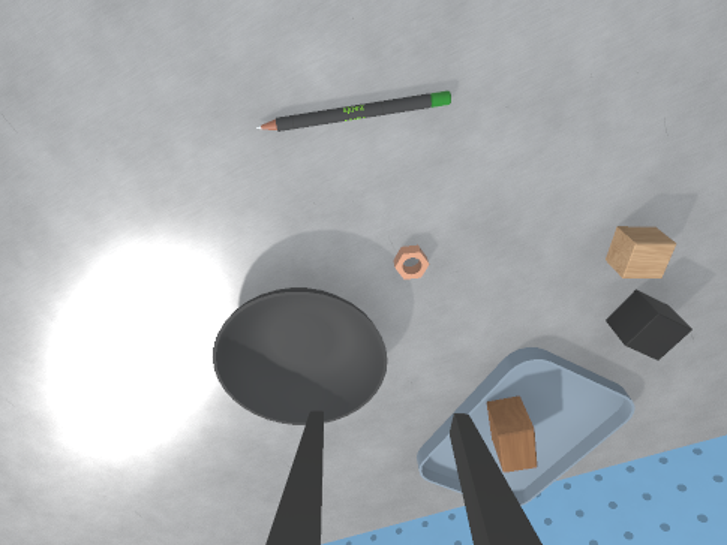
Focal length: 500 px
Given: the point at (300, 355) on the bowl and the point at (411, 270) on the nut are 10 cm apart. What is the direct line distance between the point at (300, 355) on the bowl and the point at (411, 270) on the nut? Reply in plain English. From the point at (300, 355) on the bowl to the point at (411, 270) on the nut it is 10 cm.
